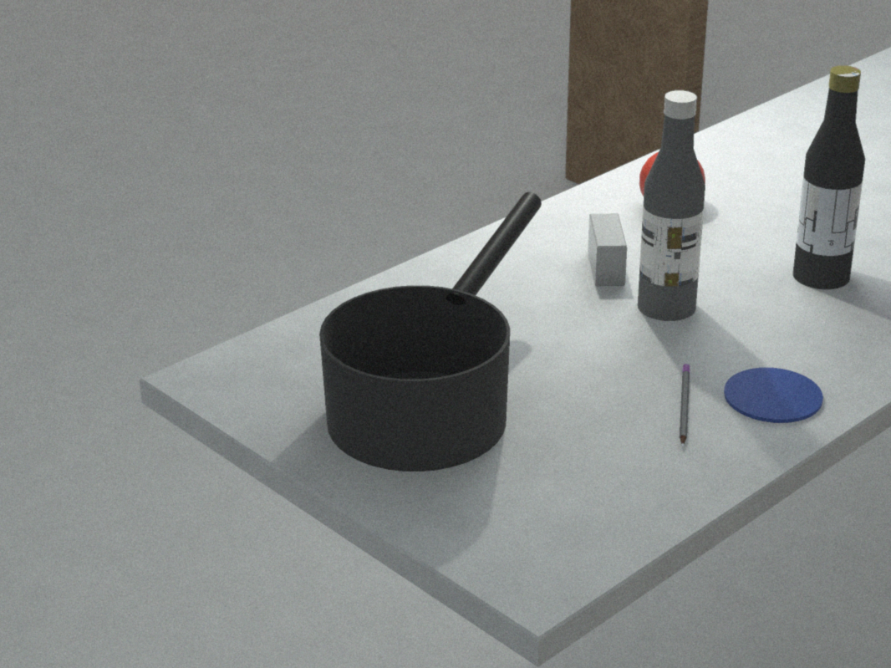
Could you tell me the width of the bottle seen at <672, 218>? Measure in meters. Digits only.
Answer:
0.06
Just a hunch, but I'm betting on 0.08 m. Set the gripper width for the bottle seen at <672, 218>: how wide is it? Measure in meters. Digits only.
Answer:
0.06
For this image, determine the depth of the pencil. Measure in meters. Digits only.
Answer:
1.55
